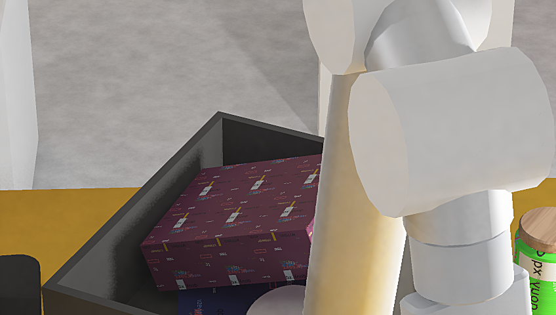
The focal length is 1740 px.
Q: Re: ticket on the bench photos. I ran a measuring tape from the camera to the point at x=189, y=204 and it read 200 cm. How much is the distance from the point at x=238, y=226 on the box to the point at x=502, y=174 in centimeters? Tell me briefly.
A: I get 74 cm.
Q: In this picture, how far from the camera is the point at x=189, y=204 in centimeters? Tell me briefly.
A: No need to estimate: it's 200 cm.
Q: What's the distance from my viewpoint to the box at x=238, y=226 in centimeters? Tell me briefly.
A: The depth is 190.3 cm.
